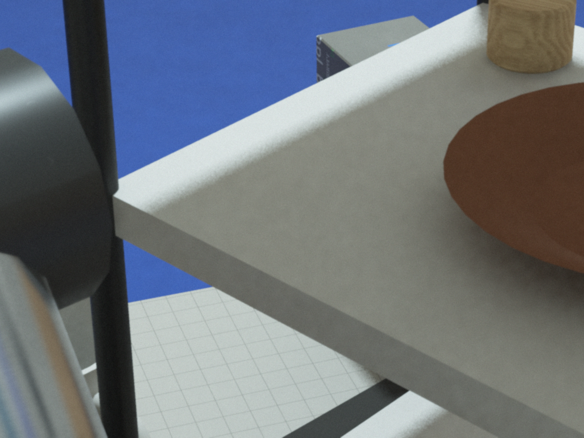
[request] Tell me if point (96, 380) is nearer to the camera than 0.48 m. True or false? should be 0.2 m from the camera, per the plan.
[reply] false
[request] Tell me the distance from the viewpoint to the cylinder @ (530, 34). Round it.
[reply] approximately 0.7 m
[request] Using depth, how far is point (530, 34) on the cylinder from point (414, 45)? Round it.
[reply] approximately 0.06 m
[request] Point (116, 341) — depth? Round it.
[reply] approximately 0.66 m
